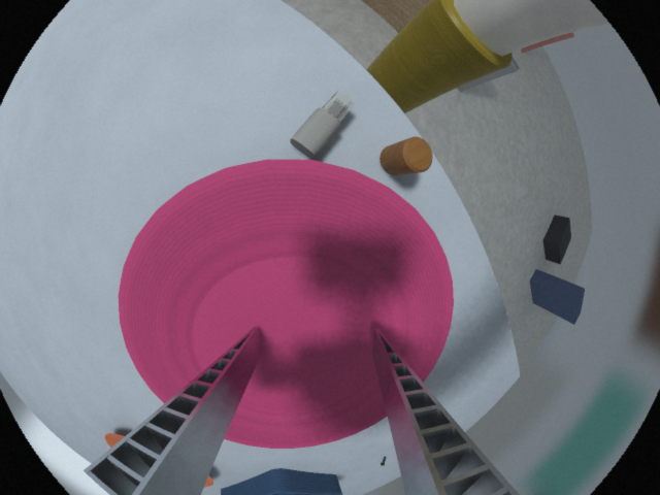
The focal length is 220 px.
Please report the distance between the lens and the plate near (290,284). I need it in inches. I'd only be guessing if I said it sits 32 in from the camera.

4.6 in

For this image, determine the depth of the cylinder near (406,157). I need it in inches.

3.6 in

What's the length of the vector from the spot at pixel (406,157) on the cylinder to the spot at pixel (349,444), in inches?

11 in

